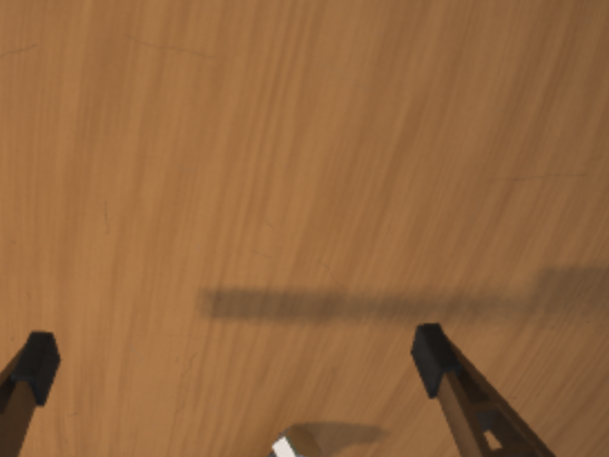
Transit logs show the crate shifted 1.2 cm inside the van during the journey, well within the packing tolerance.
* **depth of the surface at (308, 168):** 13.1 cm
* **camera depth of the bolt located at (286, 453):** 16.9 cm
